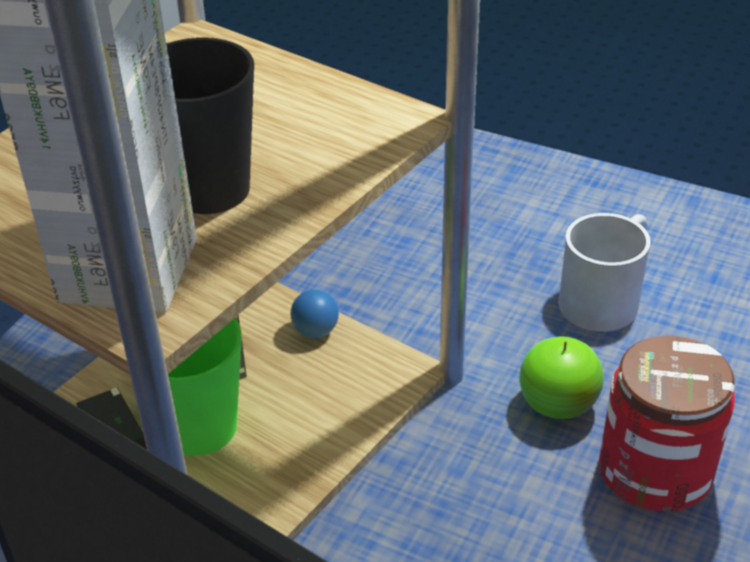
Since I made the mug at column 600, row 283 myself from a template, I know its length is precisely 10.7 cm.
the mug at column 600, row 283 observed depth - 104.9 cm.
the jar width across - 8.7 cm.
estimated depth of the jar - 86.8 cm.
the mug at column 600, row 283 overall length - 10.7 cm.
